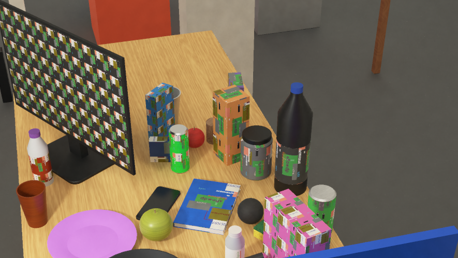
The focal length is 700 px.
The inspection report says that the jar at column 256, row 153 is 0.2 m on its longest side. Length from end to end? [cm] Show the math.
True size ≈ 20.0 cm (given)
There's nothing to calculate: the length is 20.0 cm.
